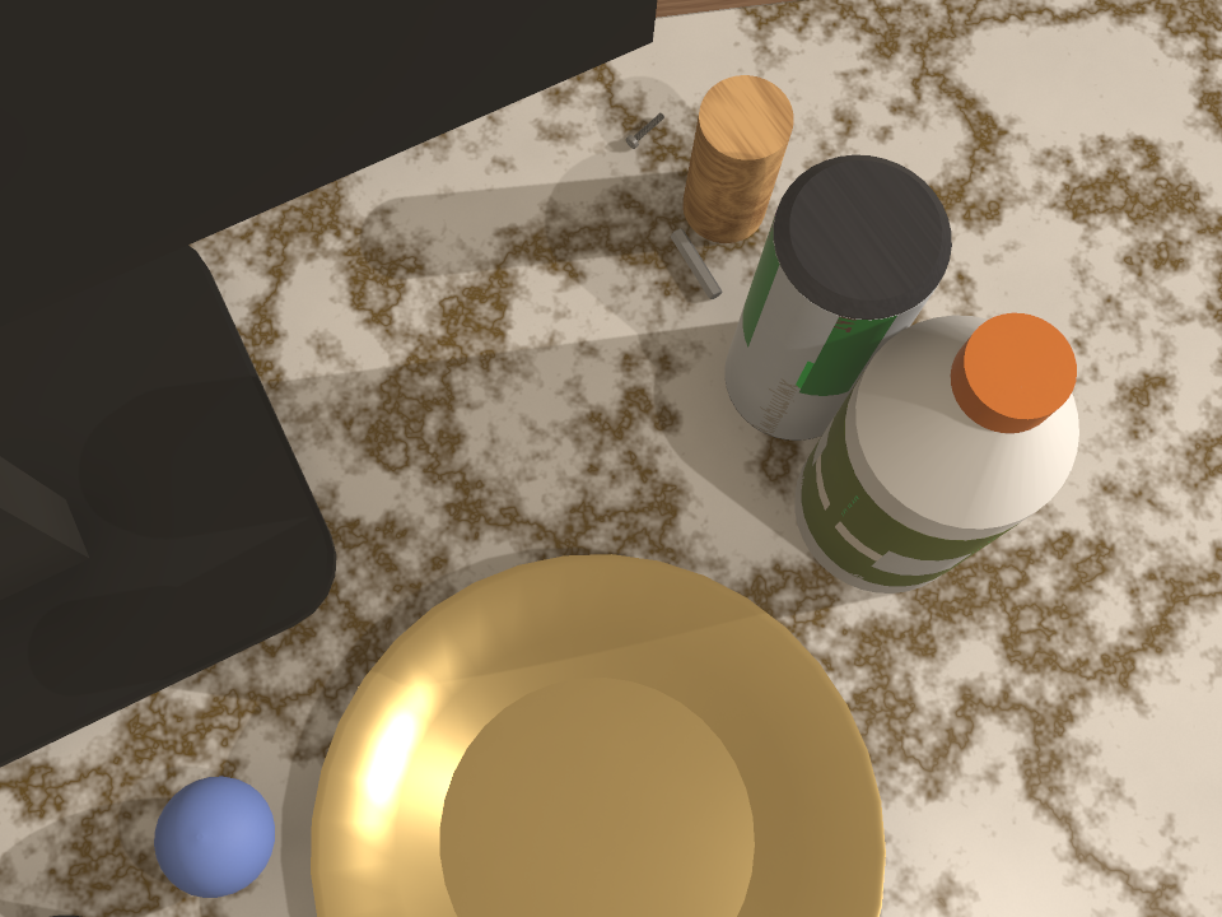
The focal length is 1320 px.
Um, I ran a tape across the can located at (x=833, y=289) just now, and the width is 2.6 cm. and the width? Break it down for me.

Real size ≈ 2.6 cm (from the question)
No estimate is needed, so the answer is 2.6 cm.
